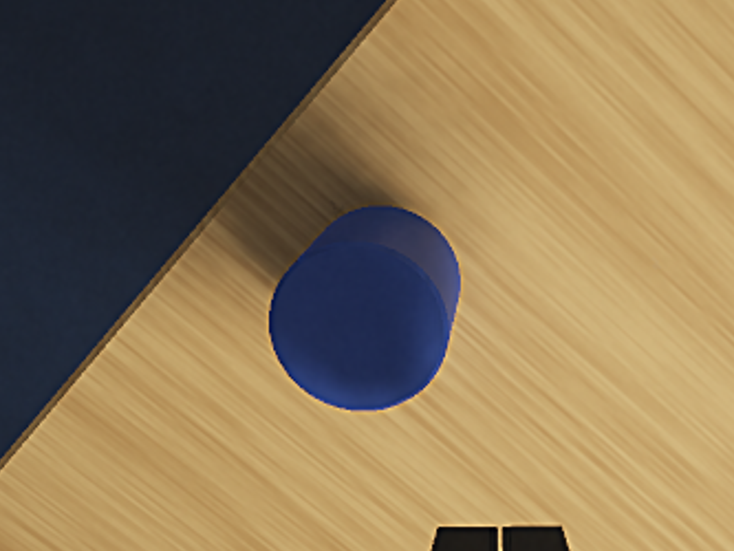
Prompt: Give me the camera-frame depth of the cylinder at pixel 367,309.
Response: 180mm

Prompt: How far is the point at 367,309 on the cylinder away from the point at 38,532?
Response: 127mm

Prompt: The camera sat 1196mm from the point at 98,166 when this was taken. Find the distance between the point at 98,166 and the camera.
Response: 1196mm

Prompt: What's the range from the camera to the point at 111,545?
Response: 253mm

